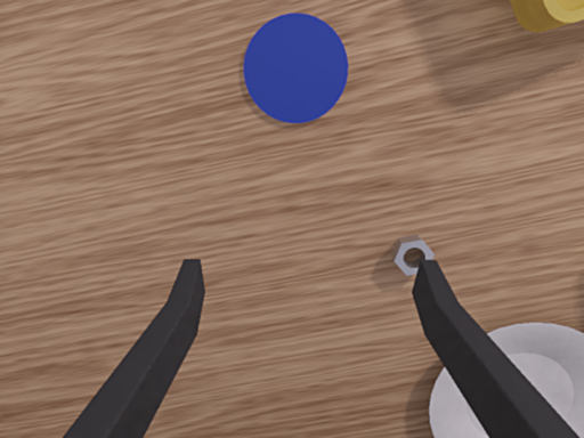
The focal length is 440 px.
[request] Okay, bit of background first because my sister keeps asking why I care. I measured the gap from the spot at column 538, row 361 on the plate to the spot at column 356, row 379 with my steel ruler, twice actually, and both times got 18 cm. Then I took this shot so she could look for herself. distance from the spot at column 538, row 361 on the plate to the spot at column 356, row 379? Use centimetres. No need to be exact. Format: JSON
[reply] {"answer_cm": 18}
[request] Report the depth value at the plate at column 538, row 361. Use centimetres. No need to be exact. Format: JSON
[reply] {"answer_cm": 44}
